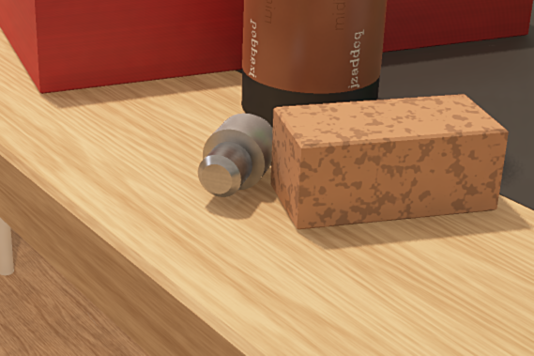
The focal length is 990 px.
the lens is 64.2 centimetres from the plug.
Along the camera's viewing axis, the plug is 64.2 centimetres out.
